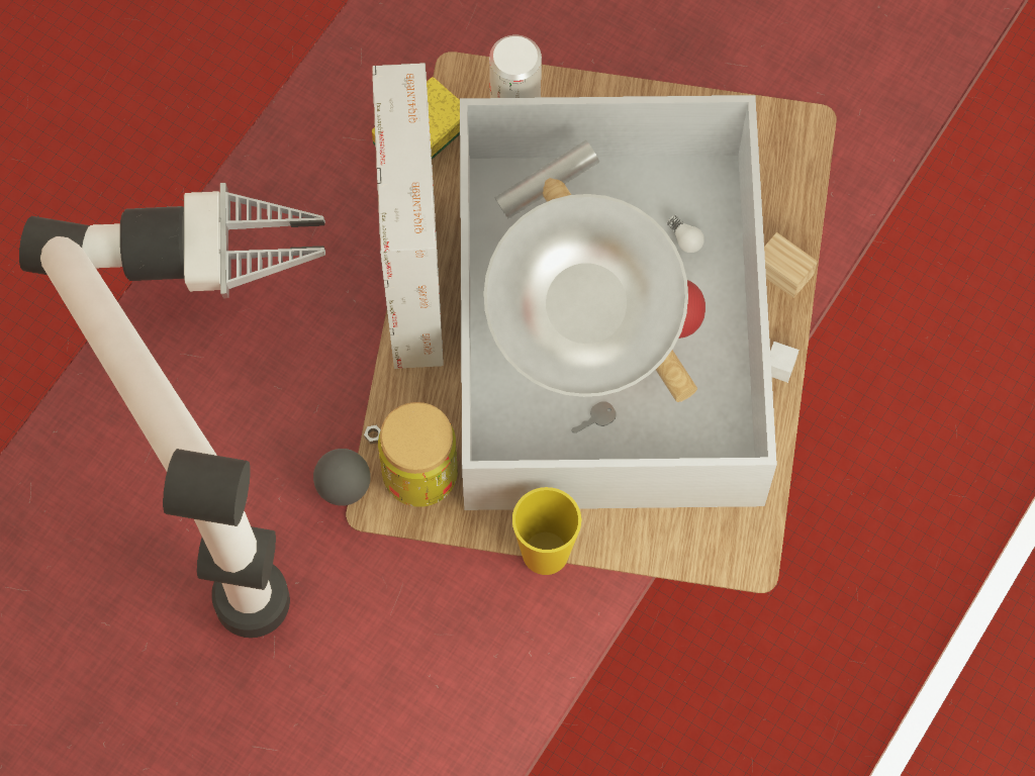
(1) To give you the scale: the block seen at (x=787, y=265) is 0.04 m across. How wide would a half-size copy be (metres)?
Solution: 0.02 m
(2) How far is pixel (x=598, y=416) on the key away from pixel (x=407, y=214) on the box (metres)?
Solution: approximately 0.25 m
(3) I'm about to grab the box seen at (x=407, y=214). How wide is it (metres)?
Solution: approximately 0.04 m
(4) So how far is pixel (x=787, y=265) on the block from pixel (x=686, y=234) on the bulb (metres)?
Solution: approximately 0.08 m
